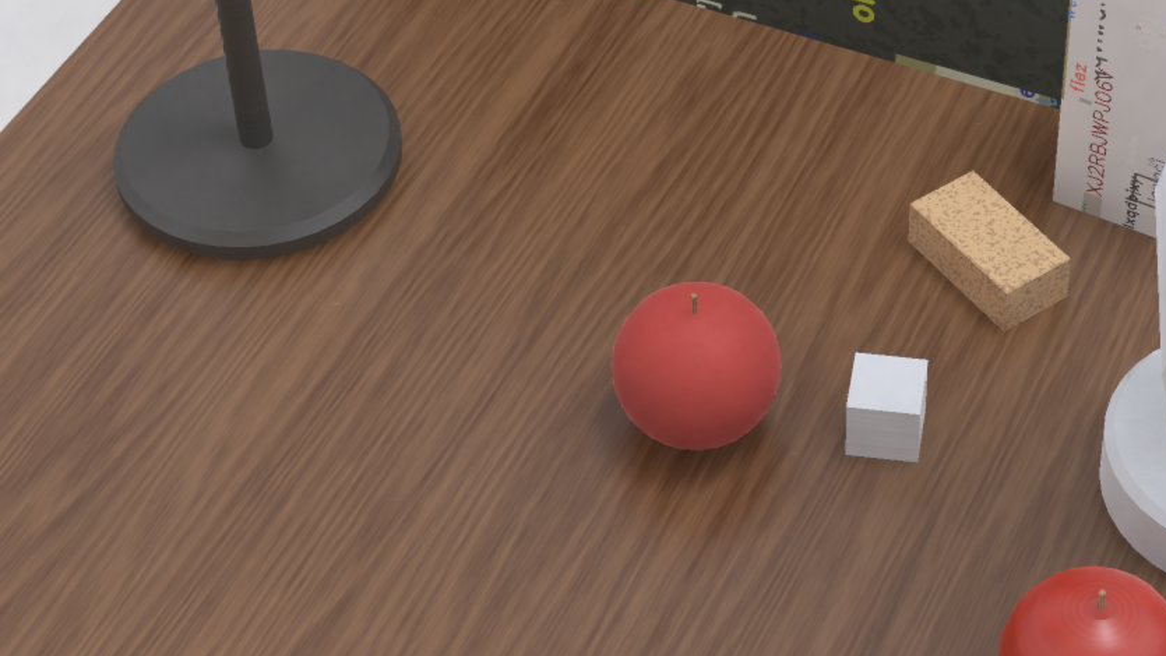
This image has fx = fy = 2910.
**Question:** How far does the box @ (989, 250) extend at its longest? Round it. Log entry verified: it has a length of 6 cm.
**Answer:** 6 cm.

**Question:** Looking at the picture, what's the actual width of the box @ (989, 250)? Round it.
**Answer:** 3 cm.

